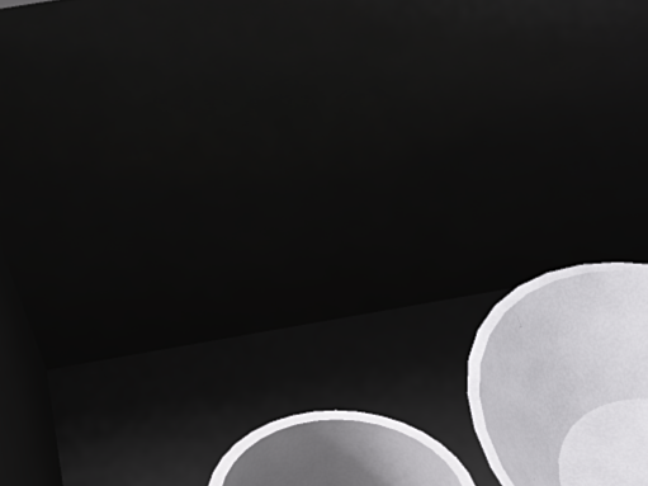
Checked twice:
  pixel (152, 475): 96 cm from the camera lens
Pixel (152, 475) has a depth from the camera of 96 cm.
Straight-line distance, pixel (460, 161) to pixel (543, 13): 10.6 cm.
